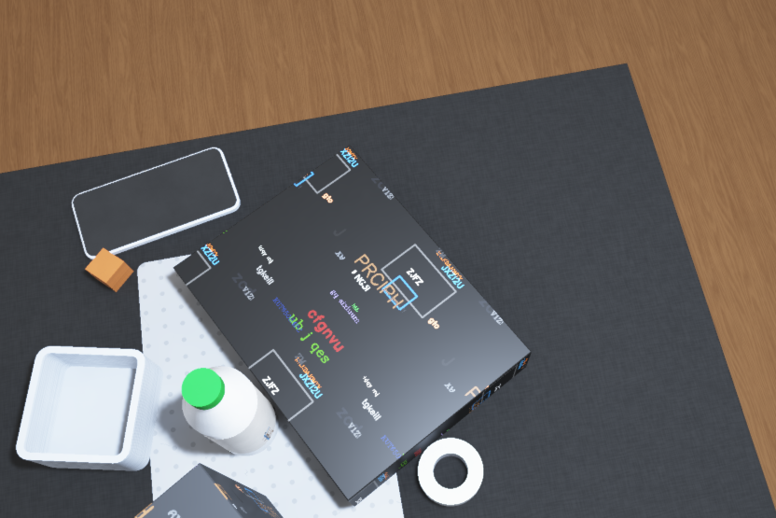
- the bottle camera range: 64.5 centimeters
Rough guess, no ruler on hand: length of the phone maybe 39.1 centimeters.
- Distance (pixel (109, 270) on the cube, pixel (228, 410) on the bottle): 24.5 centimeters
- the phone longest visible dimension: 16.1 centimeters
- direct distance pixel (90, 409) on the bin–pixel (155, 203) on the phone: 21.6 centimeters
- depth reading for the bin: 77.2 centimeters
